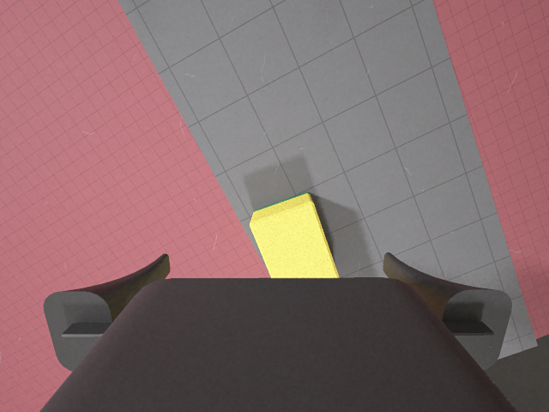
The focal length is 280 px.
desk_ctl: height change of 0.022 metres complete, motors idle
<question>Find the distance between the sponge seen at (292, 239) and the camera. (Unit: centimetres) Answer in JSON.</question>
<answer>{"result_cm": 23.8}</answer>
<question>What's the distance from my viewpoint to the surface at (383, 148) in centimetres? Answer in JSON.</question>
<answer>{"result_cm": 25.5}</answer>
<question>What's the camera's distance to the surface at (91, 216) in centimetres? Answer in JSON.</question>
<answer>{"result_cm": 28.1}</answer>
